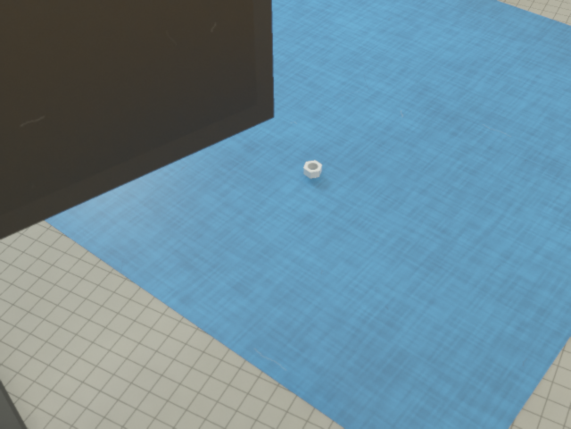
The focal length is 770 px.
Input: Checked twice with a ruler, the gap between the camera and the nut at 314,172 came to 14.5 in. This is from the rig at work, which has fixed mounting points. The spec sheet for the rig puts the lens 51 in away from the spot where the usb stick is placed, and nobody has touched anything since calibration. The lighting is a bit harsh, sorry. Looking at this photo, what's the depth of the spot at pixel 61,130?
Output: 8.6 in from the camera.
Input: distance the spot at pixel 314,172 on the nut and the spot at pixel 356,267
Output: It comes to 2.4 in.
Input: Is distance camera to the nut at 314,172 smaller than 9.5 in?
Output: No
